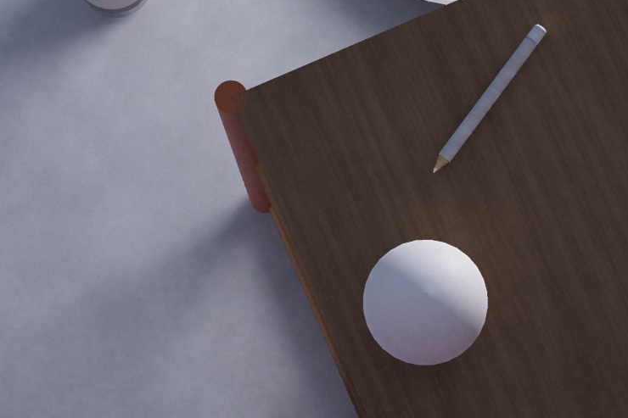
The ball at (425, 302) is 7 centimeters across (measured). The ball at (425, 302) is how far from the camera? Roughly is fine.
192 centimeters

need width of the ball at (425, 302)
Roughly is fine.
7 centimeters

